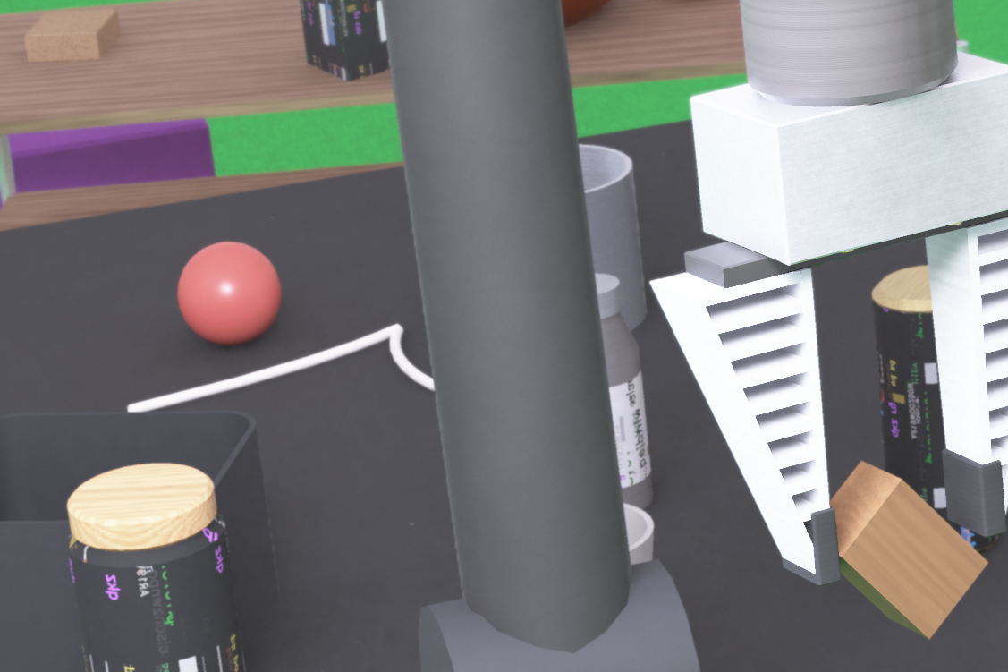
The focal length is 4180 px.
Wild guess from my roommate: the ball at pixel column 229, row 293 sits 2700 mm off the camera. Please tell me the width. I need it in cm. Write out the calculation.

Depth ≈ 232.8 cm
Edge pixels: (177, 293), (280, 293)
Apparent size = 280 − 177 = 103 px
Actual size = depth × apparent size / focal length = 232.8 × 103 / 4180 = 5.7 cm
